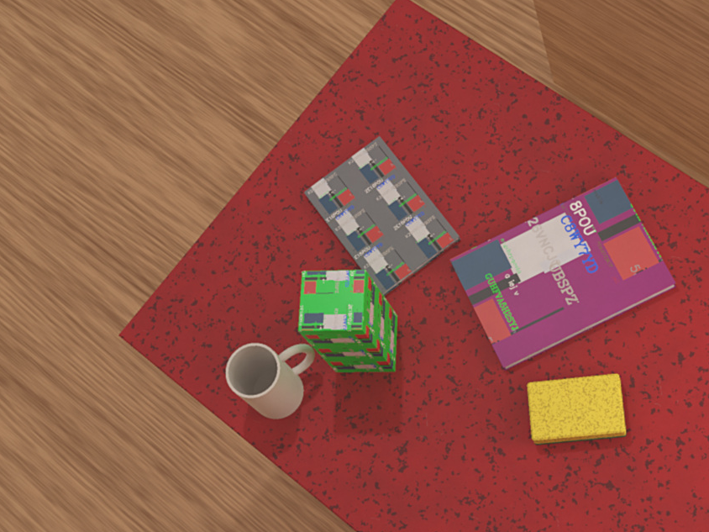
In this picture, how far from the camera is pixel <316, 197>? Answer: ~1.95 metres
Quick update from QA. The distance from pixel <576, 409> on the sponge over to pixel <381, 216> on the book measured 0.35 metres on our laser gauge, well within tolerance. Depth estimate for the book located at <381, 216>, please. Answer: ~1.9 metres
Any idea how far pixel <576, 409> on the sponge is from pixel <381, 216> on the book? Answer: 0.35 metres
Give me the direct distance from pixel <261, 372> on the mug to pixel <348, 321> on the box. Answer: ~0.23 metres
